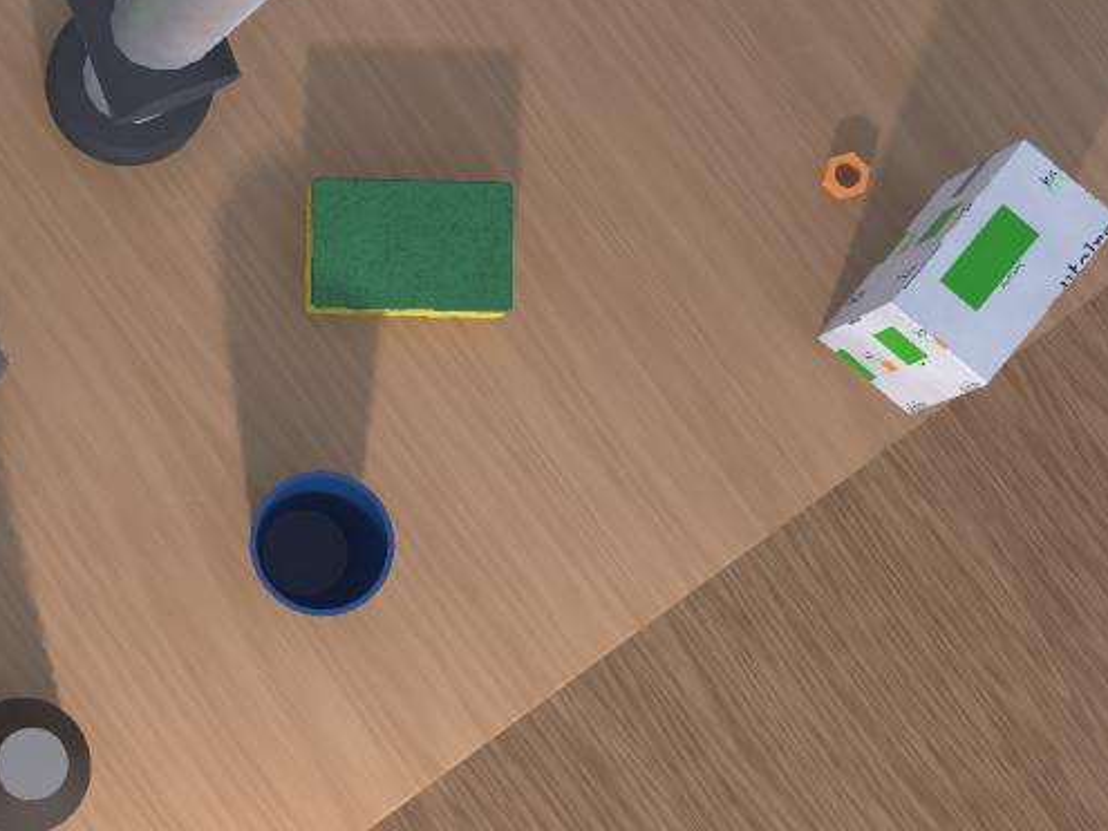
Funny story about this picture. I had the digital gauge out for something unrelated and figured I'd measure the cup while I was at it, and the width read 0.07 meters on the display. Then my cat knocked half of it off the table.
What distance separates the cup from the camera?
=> 2.53 meters from the camera.
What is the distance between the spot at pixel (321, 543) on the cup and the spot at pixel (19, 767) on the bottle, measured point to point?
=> It comes to 0.3 meters.
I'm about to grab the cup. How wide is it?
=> 0.07 meters wide.
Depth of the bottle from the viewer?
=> 2.28 meters from the camera.
